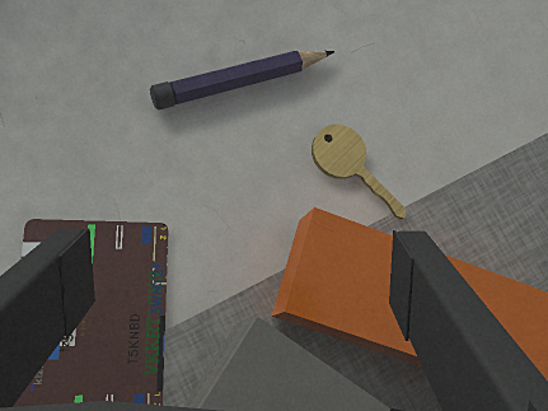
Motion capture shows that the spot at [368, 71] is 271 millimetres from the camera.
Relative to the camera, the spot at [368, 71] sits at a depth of 271 millimetres.
